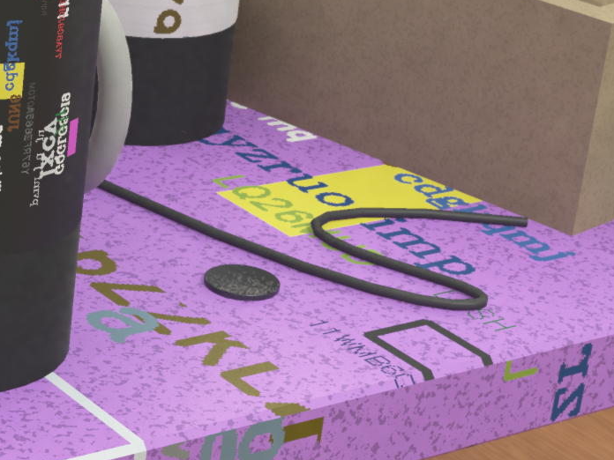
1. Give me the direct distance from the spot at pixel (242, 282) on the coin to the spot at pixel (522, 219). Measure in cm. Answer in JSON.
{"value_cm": 12.2}
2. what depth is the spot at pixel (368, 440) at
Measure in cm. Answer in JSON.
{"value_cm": 61.2}
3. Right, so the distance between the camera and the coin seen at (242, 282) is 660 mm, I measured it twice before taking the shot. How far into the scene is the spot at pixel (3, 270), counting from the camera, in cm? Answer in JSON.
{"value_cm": 56.2}
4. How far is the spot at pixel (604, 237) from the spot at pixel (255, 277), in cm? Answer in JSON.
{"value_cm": 14}
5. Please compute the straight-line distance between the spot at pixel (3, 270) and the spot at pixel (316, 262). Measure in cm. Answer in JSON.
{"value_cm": 15}
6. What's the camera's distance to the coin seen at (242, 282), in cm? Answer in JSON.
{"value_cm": 66}
